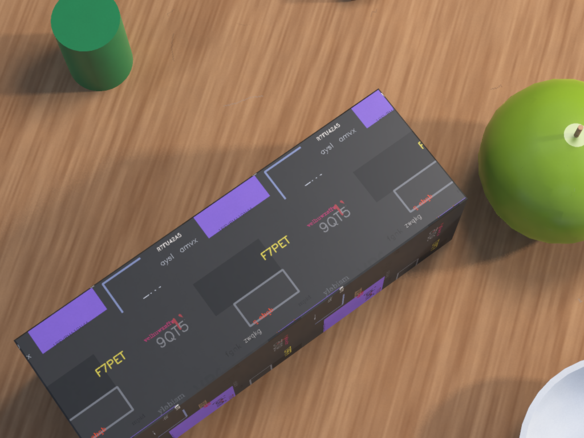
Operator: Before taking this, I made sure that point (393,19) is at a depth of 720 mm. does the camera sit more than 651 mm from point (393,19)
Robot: yes
